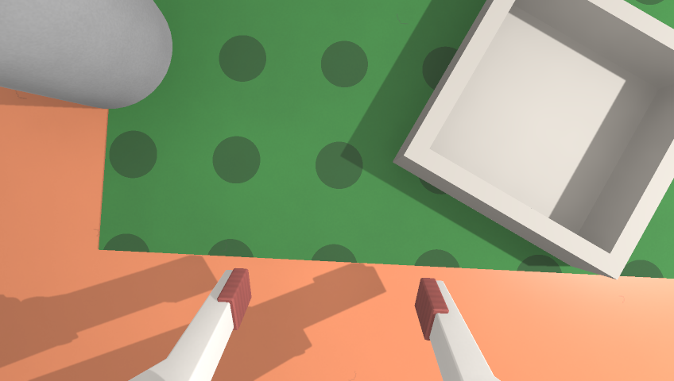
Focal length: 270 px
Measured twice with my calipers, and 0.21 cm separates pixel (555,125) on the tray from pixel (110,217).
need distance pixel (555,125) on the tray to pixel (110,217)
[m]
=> It looks closer to 0.21 m, so I'd double-check that 0.21 cm.
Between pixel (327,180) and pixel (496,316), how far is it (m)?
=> about 0.101 m
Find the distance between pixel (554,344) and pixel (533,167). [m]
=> about 0.083 m
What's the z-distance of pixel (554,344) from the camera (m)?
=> about 0.125 m
